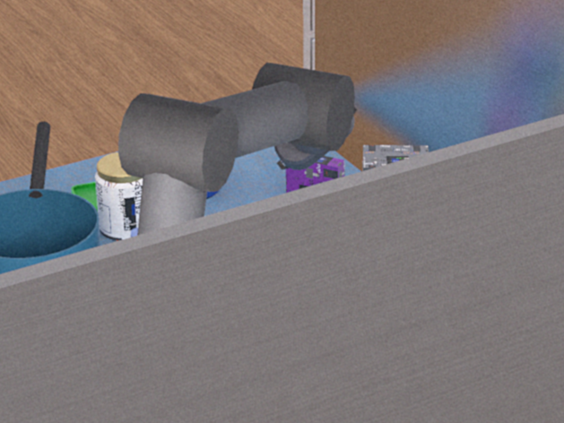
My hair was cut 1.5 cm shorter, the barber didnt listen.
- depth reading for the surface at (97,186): 248 cm
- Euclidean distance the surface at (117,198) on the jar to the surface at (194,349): 105 cm
